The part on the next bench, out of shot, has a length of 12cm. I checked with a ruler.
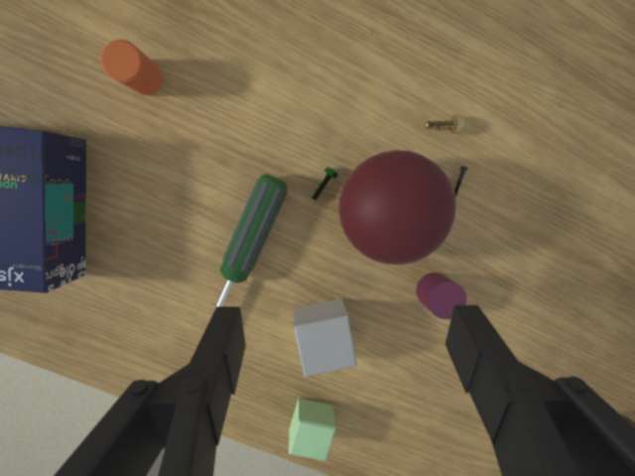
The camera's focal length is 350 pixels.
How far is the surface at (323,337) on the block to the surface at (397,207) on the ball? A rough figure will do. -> 9cm
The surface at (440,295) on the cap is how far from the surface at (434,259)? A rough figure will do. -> 3cm
